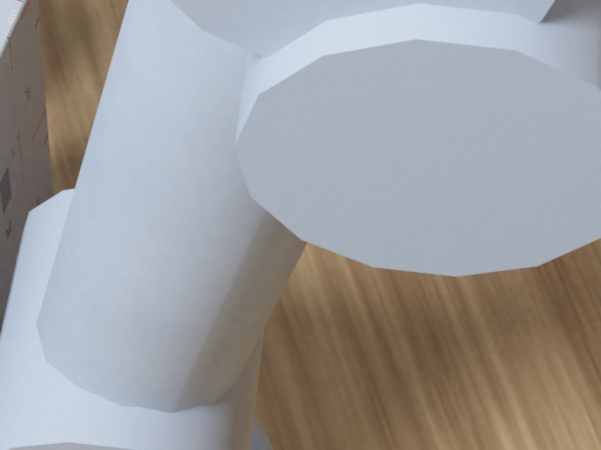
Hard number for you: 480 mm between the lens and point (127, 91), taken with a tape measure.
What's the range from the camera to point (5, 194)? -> approximately 714 mm
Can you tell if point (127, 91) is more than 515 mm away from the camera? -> no
